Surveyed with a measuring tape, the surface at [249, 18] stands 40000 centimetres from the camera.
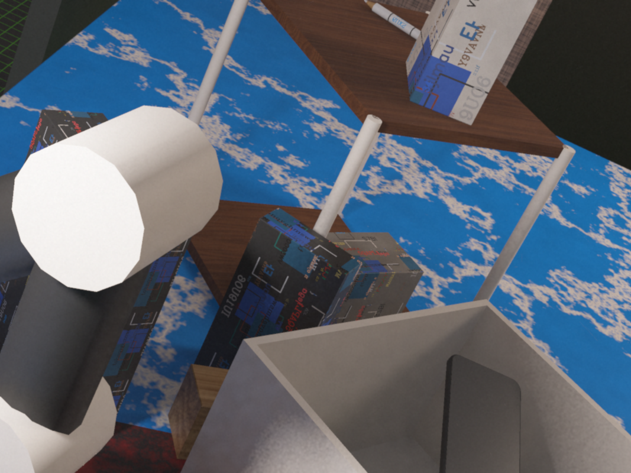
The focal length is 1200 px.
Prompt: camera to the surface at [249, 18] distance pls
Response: Roughly 197.9 centimetres. The 40000 centimetres figure must have the wrong number or unit.

